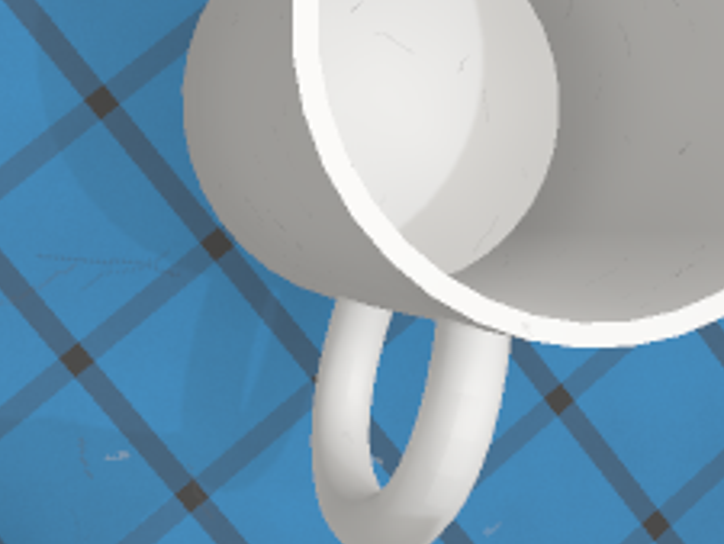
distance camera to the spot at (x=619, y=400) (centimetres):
28
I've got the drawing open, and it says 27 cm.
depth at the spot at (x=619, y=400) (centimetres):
27
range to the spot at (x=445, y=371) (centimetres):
17
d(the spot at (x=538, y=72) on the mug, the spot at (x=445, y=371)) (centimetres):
10
